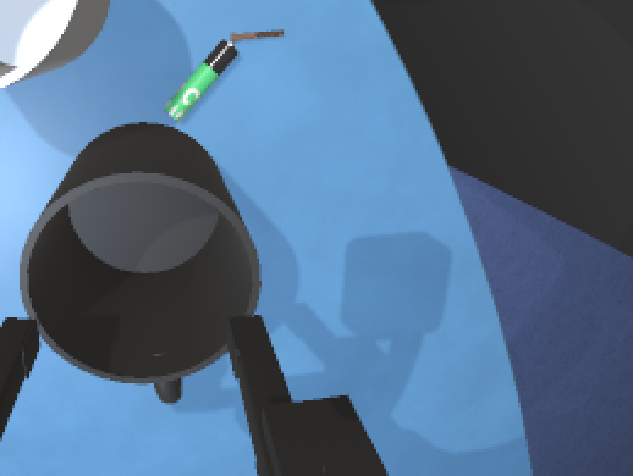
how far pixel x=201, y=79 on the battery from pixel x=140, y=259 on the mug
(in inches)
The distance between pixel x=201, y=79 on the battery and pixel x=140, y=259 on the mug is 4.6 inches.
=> 4.6 inches
